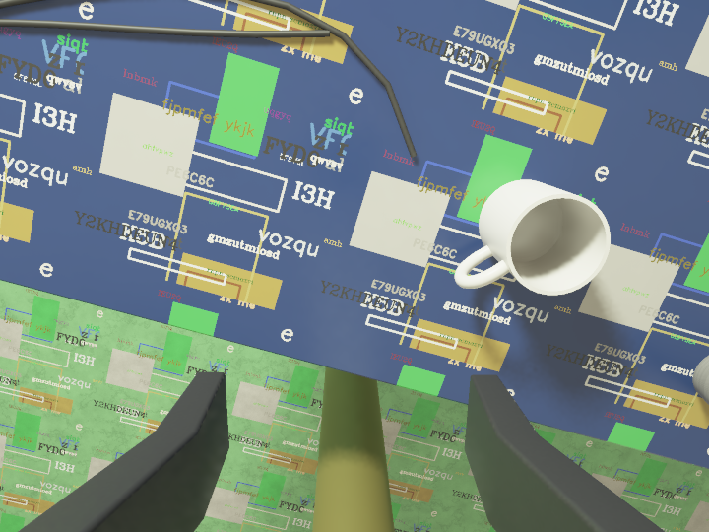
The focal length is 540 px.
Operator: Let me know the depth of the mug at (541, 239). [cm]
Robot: 45.1 centimetres
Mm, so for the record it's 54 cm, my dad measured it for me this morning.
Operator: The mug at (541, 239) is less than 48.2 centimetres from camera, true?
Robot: no
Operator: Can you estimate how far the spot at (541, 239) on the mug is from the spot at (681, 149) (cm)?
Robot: 15.9 centimetres
